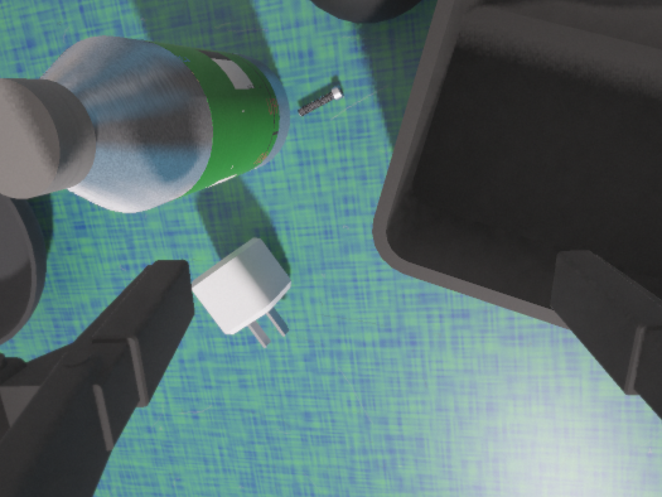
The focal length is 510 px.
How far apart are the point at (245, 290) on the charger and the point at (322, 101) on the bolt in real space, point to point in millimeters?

95 millimetres.

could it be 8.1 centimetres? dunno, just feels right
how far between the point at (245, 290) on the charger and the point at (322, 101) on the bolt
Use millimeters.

95 millimetres.

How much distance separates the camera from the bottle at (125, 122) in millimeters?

144 millimetres.

